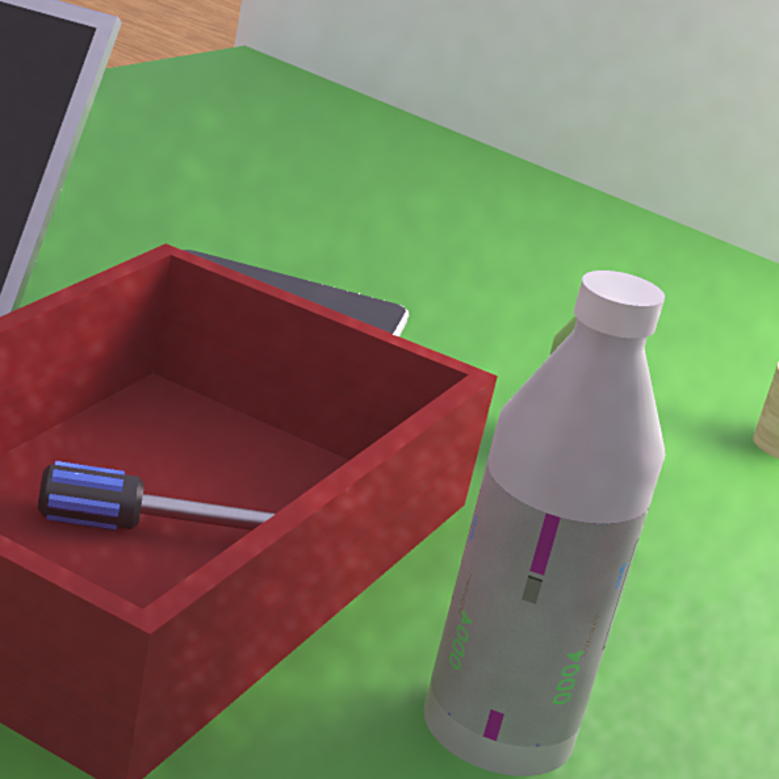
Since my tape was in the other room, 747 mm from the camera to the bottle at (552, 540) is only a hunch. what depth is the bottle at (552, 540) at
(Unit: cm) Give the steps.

Real size: about 20.8 cm
Endpoints: (480, 766), (631, 275)
Apparent size = sqrt((631 - 480)^2 + (766 - 275)^2) = 514 px
Focal length: about 1730 px
Distance from the camera = focal length * real size / apparent size = 1730 * 20.8 / 514 = 70.0 cm
